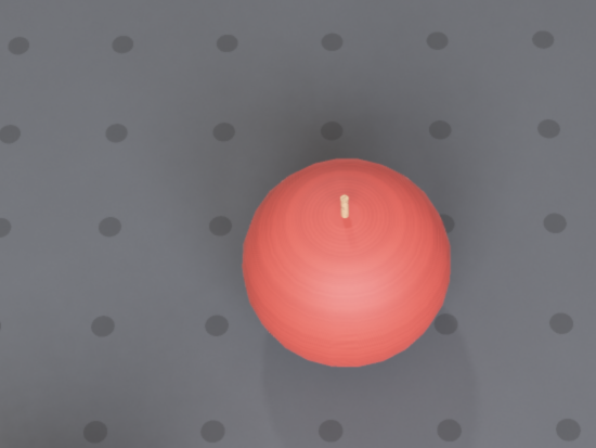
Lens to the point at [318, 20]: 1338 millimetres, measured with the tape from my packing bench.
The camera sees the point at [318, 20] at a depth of 1338 millimetres.
